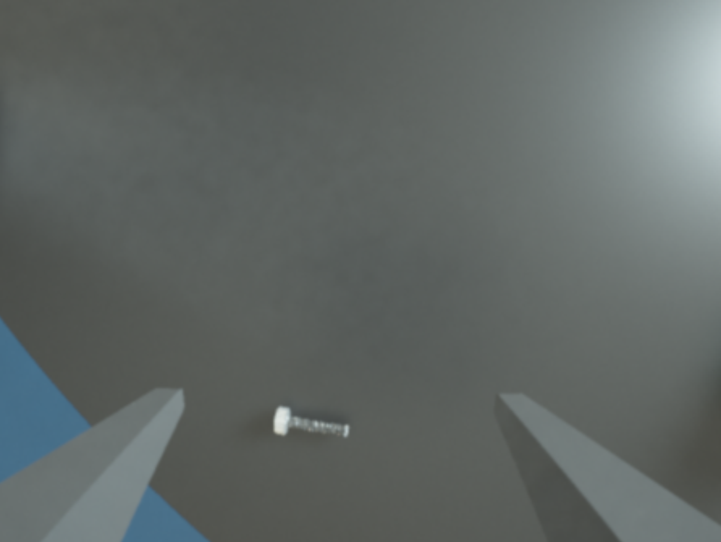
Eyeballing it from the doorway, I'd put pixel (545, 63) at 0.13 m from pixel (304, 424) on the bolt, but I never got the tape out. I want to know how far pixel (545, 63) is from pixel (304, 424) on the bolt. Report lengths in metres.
0.155 m
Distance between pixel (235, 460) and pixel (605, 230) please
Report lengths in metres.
0.162 m
